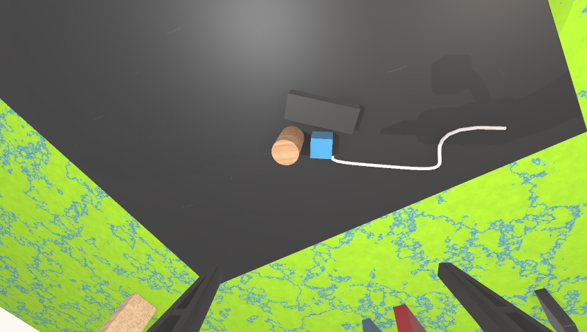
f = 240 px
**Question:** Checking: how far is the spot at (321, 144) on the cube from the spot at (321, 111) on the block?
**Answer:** It comes to 5.1cm.

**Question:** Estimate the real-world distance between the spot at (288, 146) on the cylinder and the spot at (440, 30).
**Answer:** About 24.8cm apart.

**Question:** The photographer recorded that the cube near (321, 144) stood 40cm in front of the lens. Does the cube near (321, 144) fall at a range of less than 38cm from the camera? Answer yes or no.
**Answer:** No

